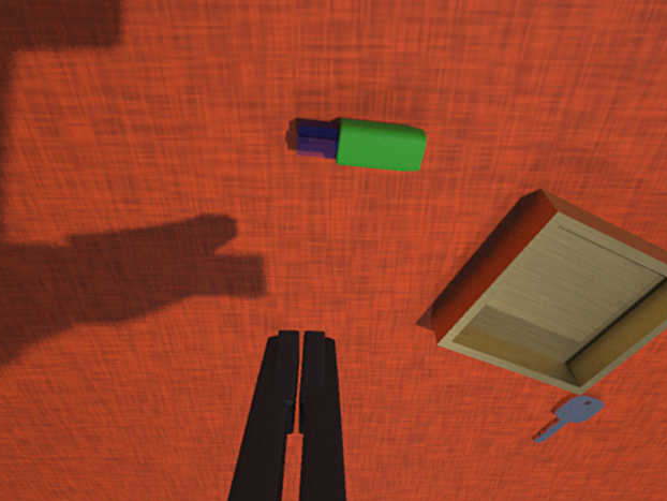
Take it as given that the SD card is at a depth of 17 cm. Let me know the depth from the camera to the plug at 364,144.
17.2 cm
